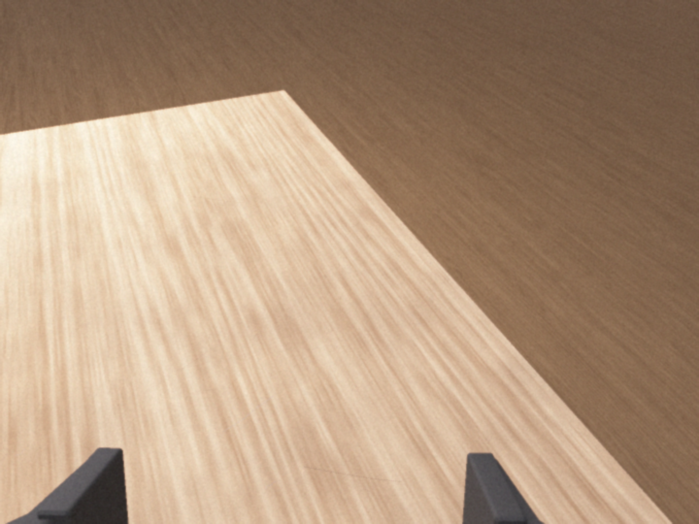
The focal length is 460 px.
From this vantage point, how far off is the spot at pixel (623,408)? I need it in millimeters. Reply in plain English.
That's 1050 mm.
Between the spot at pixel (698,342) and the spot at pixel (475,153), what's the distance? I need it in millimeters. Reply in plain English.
My estimate is 979 mm.
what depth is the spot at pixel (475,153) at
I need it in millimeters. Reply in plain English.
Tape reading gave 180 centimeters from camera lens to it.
1800 mm, as you mentioned.
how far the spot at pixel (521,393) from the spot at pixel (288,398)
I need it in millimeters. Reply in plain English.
I get 139 mm.
